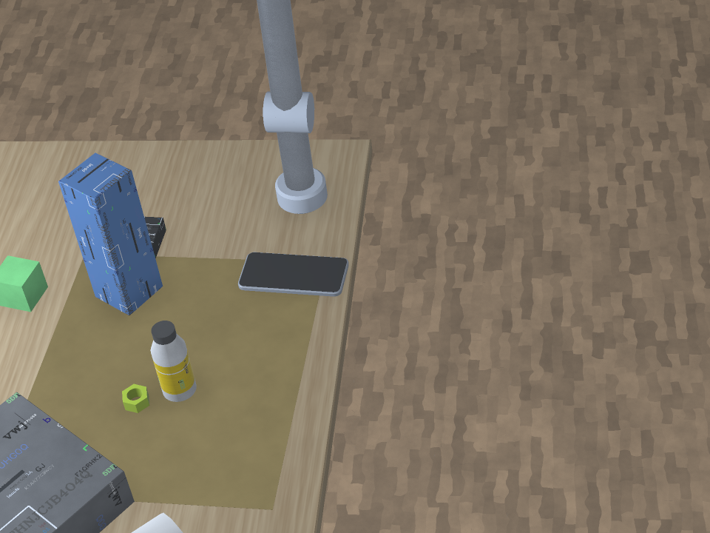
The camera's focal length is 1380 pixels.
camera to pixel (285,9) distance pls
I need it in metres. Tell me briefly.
1.84 m.
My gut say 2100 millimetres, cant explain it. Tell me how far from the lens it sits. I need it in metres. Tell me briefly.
About 1.84 m.
